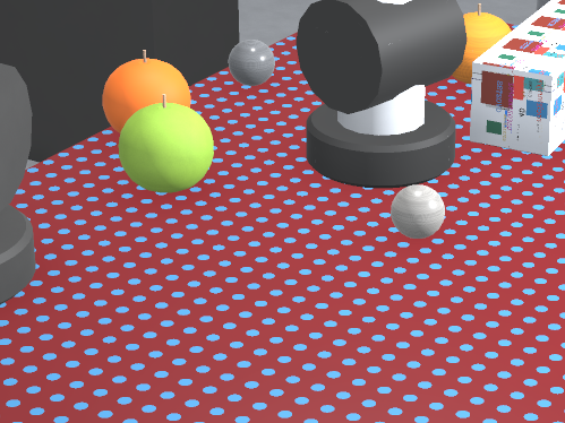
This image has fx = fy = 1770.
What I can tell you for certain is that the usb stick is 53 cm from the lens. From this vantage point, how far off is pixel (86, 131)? around 296 cm
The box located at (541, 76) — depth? around 136 cm
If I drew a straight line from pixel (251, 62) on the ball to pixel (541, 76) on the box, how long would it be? around 27 cm
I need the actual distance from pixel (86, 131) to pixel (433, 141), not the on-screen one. around 169 cm
